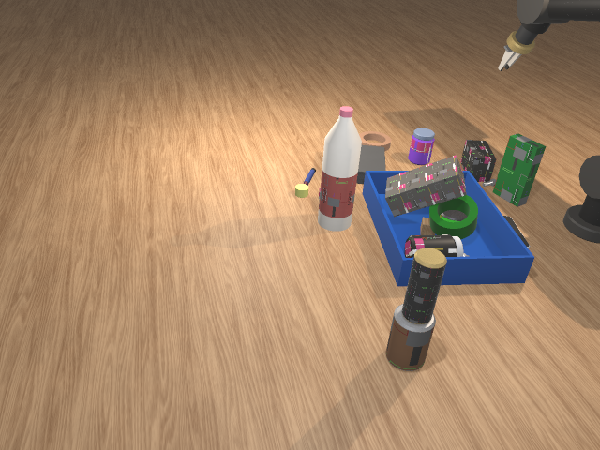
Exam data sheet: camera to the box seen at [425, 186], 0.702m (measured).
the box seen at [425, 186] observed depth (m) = 0.702
